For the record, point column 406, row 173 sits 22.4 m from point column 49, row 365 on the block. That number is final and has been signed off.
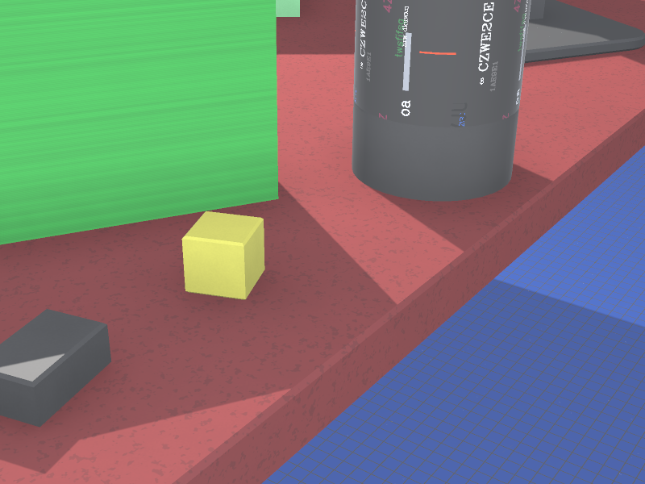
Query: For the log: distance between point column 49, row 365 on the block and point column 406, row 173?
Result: Roughly 22.4 centimetres. The 22.4 m figure must have the wrong number or unit.
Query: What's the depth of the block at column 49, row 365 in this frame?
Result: around 30.9 centimetres
